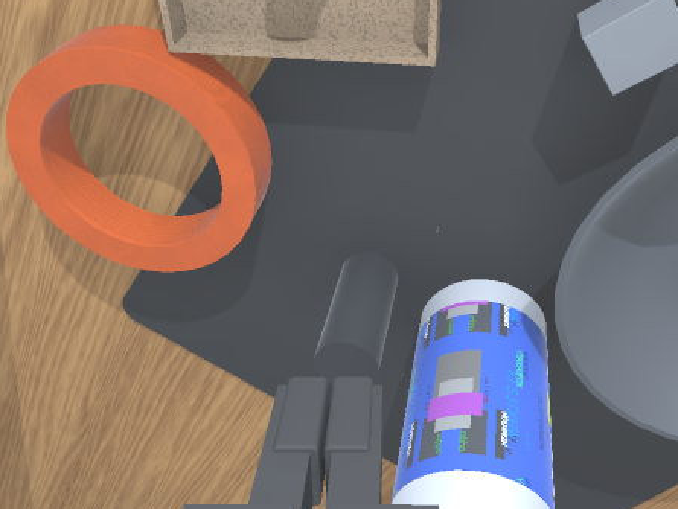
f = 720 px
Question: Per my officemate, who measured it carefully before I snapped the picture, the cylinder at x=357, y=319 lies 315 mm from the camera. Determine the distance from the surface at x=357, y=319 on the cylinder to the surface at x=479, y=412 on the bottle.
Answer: around 67 mm

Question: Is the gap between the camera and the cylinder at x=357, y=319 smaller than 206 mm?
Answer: no

